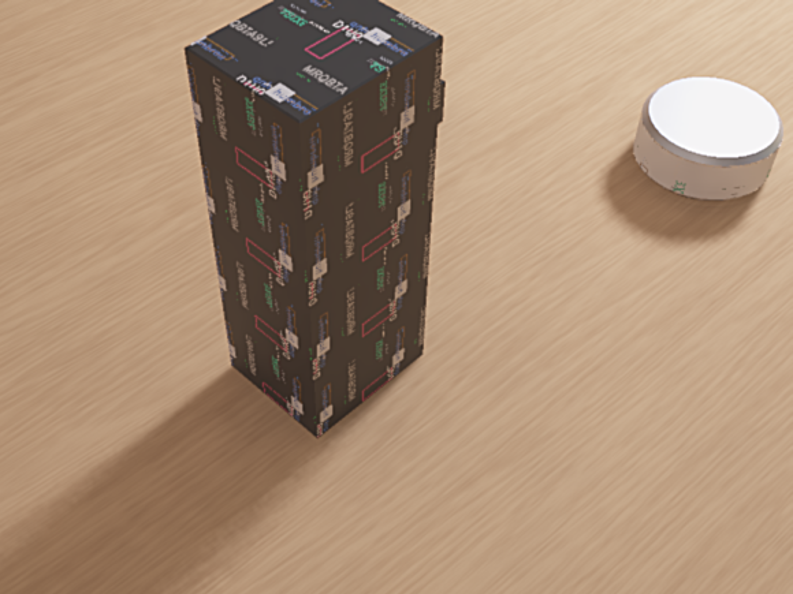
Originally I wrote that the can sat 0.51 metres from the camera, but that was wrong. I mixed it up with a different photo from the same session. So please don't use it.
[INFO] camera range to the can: 0.64 metres
